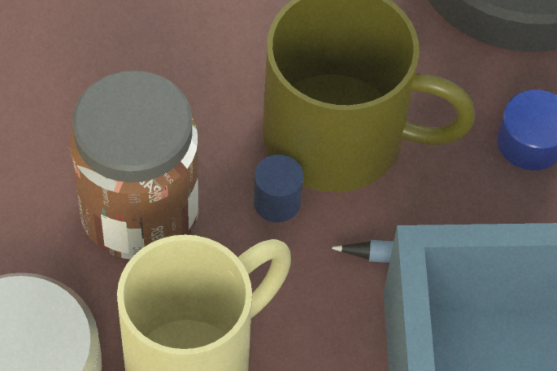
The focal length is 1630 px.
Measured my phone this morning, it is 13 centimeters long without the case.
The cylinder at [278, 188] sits 89.7 centimeters from the camera.
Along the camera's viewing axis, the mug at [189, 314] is 88.2 centimeters out.
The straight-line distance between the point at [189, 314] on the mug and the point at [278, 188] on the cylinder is 8.6 centimeters.
